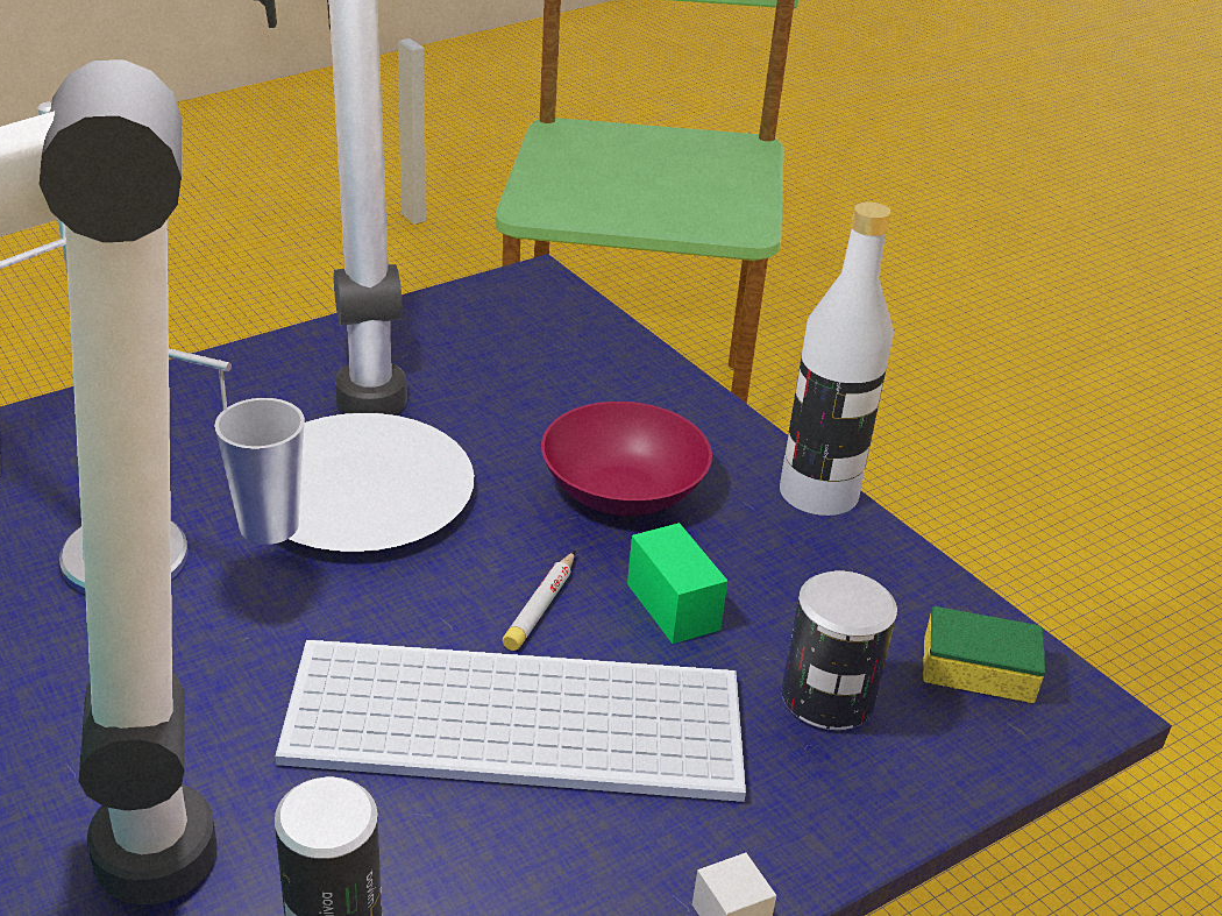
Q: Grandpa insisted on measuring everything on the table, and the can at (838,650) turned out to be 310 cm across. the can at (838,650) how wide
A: It looks closer to 7.1 cm, so I'd double-check that 310 cm.
